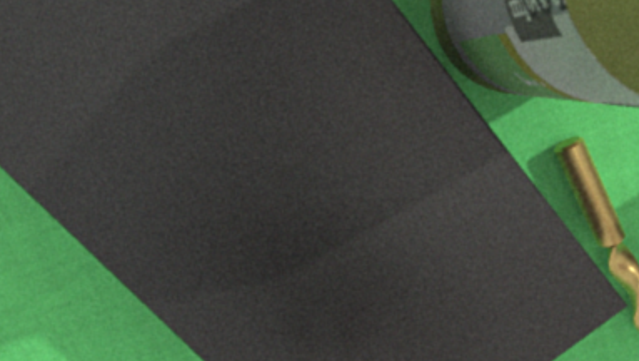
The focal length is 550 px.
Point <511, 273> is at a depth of 13.2 centimeters.
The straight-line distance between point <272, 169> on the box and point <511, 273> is 6.3 centimeters.
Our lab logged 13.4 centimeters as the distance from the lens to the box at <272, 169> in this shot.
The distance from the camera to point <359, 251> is 13.8 centimeters.
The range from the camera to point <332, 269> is 13.9 centimeters.
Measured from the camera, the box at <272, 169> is 13.4 centimeters away.
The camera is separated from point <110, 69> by 13 centimeters.
